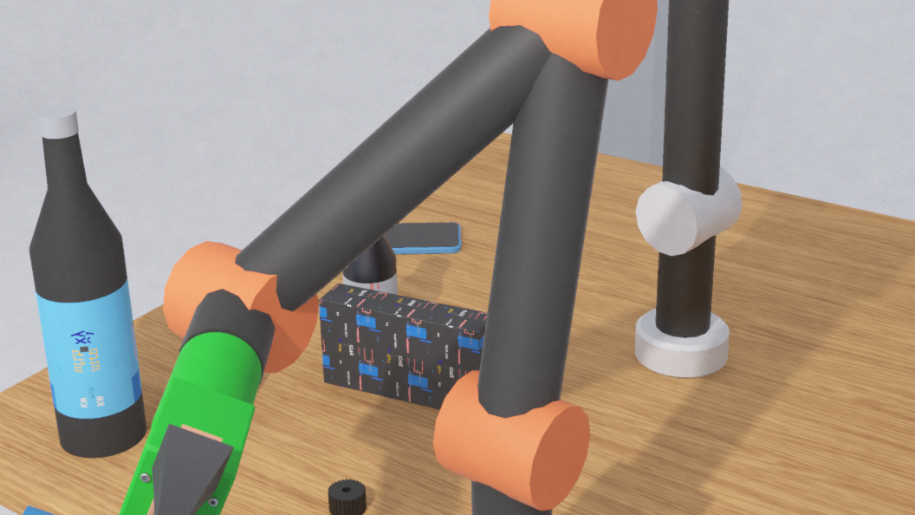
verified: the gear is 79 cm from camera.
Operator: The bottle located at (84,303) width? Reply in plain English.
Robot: 5 cm
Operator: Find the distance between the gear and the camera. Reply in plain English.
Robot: It's 79 cm away.
